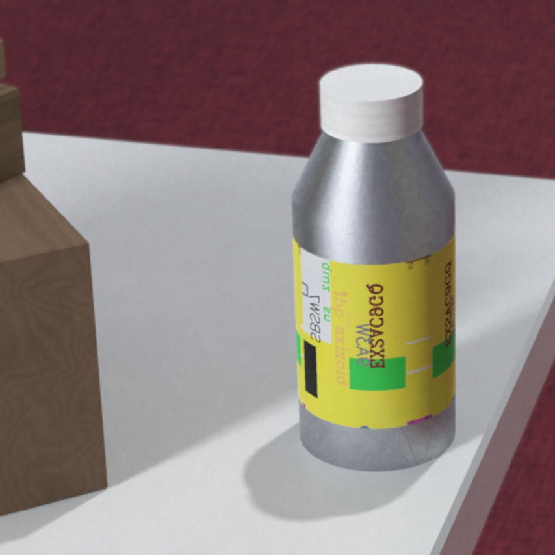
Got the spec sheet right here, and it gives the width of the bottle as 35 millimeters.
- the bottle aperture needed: 35 millimeters.
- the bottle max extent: 90 millimeters.
